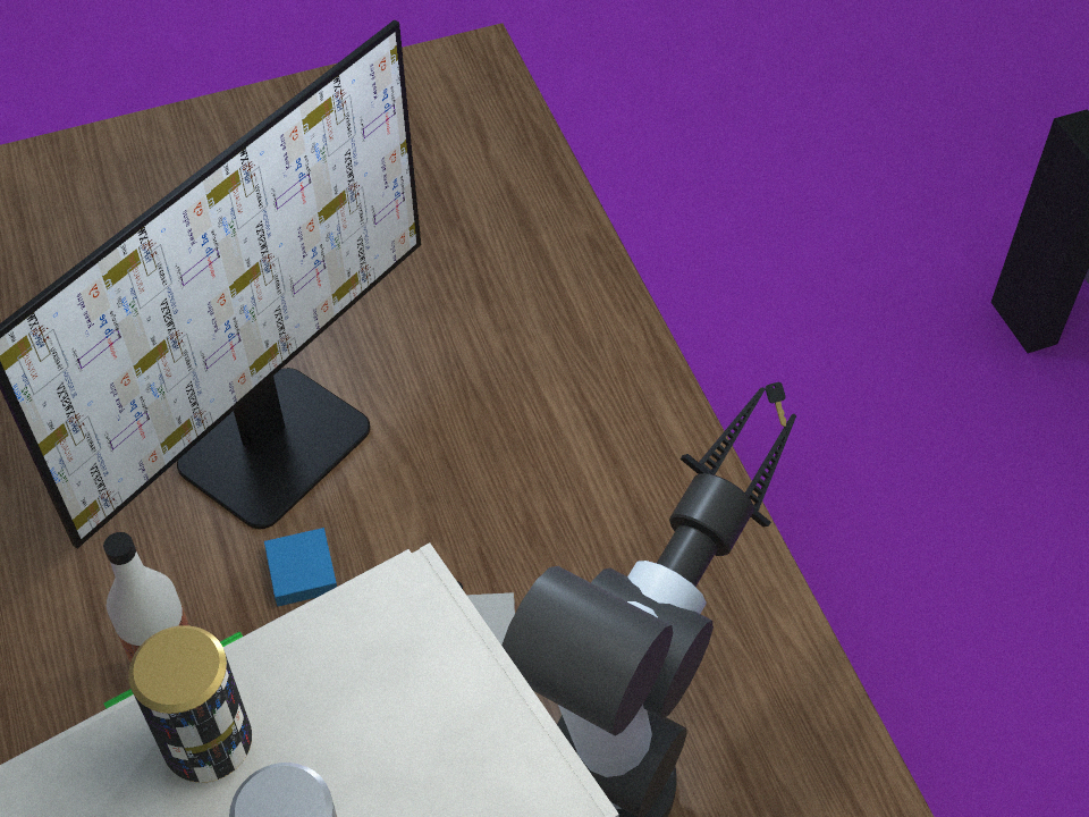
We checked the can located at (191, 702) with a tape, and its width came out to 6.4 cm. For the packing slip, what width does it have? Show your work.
Actual span ≈ 6.4 cm, as given
No estimate is needed, so the answer is 6.4 cm.
